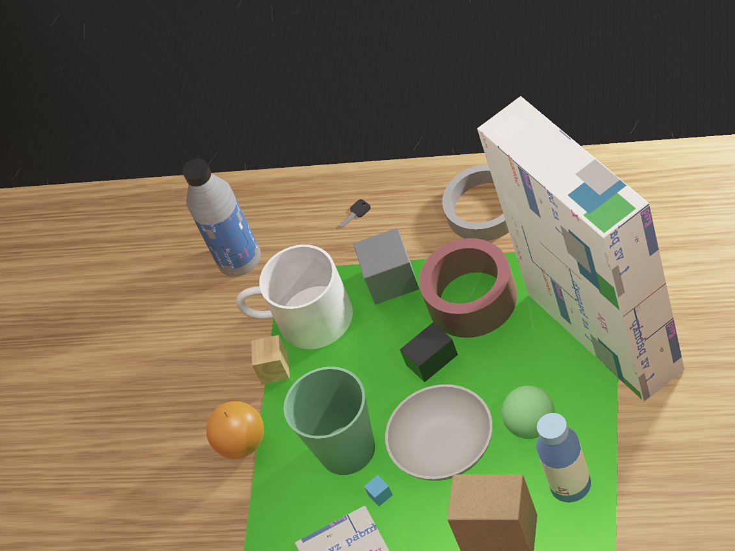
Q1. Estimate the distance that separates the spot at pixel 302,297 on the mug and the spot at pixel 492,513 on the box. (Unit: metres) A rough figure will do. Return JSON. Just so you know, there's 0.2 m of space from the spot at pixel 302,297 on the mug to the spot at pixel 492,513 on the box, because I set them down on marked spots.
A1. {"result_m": 0.2}

